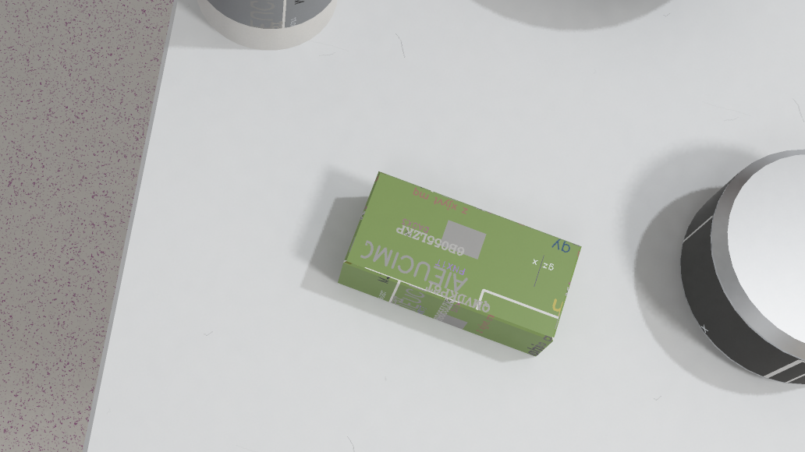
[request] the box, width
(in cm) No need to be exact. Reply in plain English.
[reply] I'd put it at 4 cm.
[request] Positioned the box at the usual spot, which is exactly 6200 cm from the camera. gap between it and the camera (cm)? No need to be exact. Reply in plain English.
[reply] Roughly 35 cm. The 6200 cm figure must have the wrong number or unit.
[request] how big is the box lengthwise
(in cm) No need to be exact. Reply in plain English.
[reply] About 8 cm, I think.
